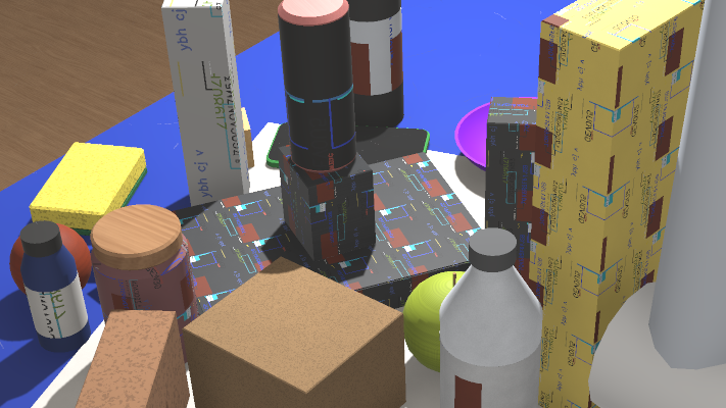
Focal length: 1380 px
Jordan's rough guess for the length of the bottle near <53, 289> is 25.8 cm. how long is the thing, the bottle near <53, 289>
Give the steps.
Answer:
Distance from the camera: about 107.9 cm
Edges: (37, 221), (67, 351)
Size in pixels = sqrt((67 - 37)^2 + (351 - 221)^2) = 133 px
Physical size = distance from the camera * size in pixels / focal length = 107.9 * 133 / 1380 = 10.4 cm
